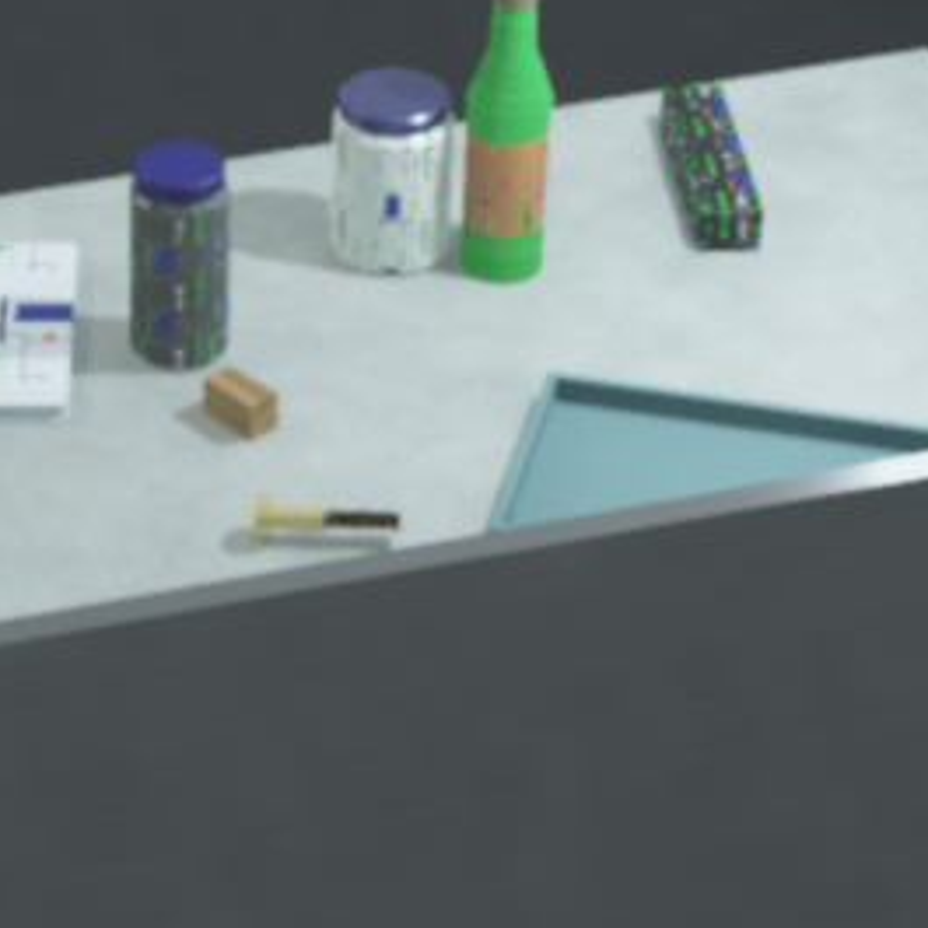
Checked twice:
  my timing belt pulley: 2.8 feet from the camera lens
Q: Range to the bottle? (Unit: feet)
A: The camera is 9.4 feet from the bottle.
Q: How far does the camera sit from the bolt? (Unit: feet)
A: 8.8 feet, roughly.
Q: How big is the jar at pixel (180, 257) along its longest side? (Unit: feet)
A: It's about 0.5 feet long.
